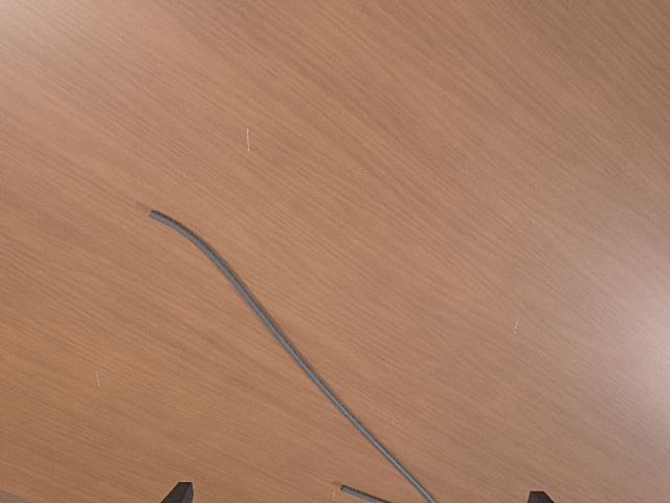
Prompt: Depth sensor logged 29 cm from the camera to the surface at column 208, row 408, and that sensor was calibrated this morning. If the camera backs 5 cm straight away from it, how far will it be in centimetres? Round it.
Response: That would be 34 cm.

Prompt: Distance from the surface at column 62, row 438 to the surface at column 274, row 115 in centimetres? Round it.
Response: It comes to 27 cm.

